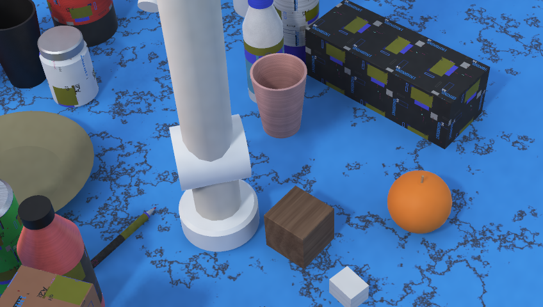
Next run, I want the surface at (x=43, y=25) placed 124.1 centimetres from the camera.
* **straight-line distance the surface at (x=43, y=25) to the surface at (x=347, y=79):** 46.6 centimetres
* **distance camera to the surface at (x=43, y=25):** 119.5 centimetres
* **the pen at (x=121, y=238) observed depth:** 90.8 centimetres
